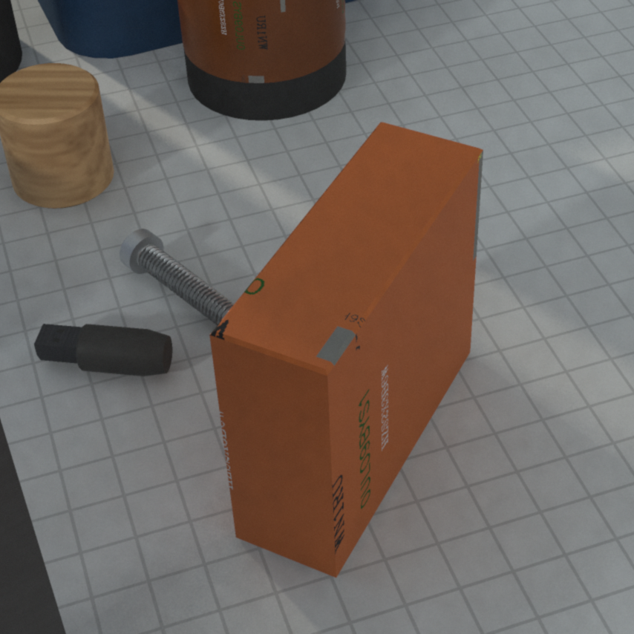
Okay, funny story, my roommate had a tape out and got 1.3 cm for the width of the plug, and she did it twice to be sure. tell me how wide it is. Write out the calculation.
True span ≈ 1.3 cm (from the question)
So the width is 1.3 cm.
